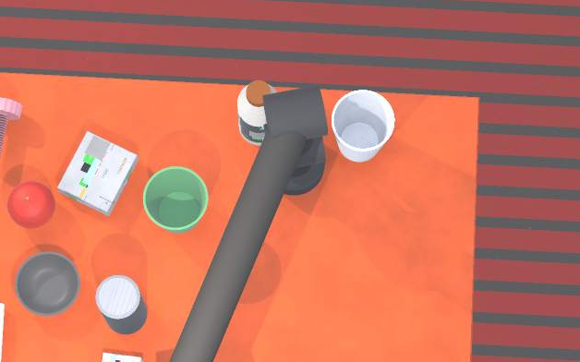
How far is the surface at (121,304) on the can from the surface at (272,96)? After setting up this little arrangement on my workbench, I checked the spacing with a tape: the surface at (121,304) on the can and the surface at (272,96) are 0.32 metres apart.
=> 0.32 metres
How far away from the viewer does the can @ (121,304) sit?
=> 2.25 metres
